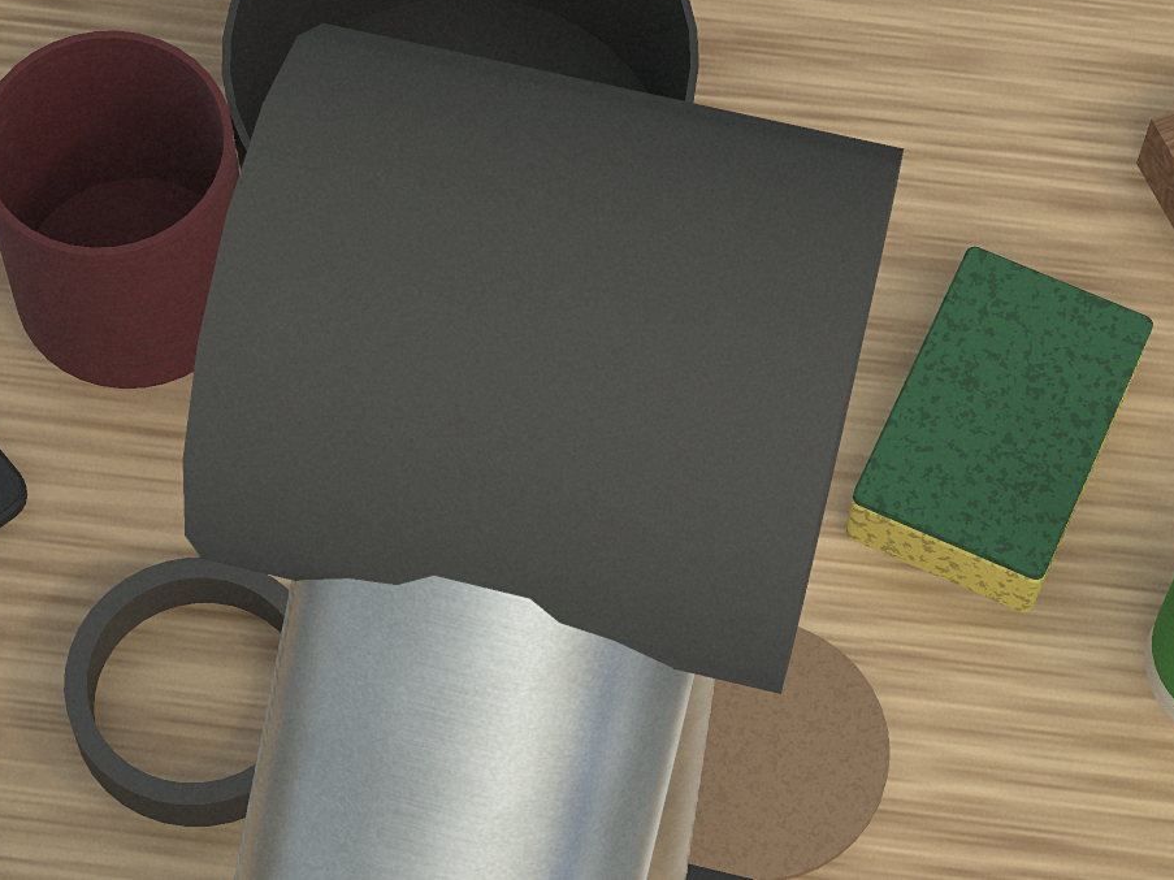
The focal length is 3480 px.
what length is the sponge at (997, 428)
0.12 m
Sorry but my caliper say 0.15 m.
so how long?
0.15 m
